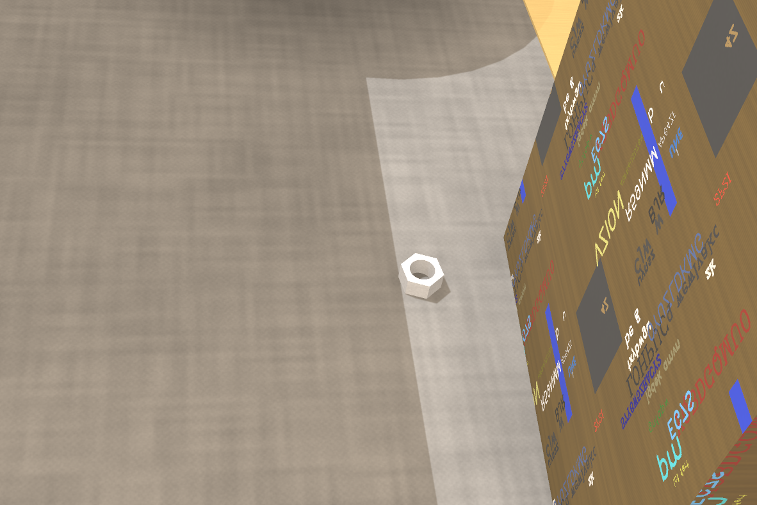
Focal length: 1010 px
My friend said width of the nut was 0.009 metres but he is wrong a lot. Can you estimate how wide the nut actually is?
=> About 0.014 metres across.
